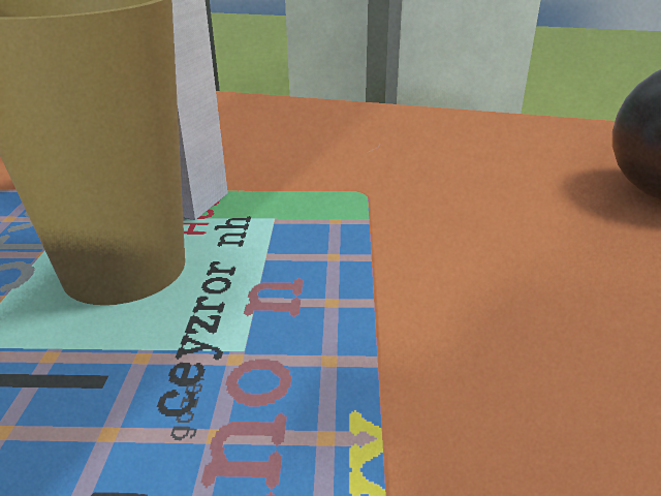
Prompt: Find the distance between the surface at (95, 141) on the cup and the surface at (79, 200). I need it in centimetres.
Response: around 2.2 centimetres

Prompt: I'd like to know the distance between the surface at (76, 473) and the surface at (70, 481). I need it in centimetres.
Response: around 0.2 centimetres

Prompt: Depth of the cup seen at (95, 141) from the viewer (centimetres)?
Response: around 17.3 centimetres

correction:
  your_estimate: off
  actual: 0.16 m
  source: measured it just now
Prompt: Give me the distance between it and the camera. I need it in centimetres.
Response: 16 centimetres

